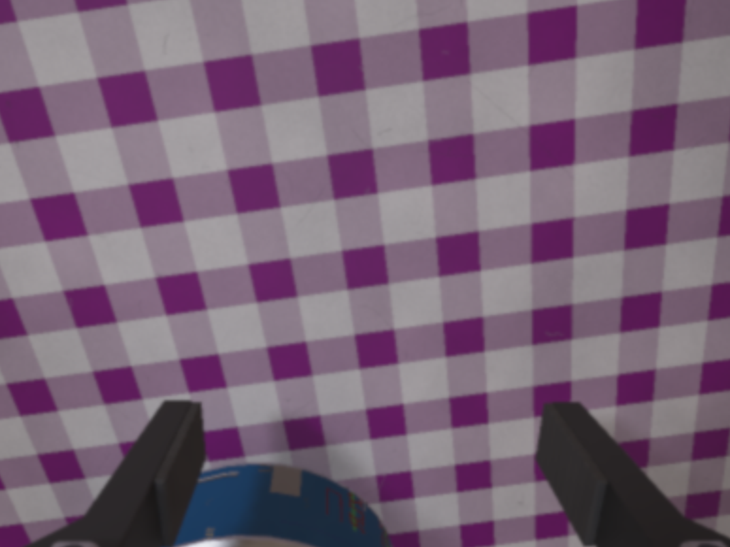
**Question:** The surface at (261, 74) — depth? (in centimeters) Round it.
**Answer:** The surface at (261, 74) sits about 11 centimetres away.

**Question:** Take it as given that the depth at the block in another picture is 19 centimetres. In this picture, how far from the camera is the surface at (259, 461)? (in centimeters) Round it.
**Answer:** Roughly 15 centimetres from the viewpoint.

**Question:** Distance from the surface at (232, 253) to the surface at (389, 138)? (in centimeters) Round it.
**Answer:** Straight line: 5 centimetres.

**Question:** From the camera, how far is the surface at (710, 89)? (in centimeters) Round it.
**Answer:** I'd estimate 12 centimetres.

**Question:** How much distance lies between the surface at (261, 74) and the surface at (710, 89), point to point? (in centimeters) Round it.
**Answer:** It's about 11 centimetres.

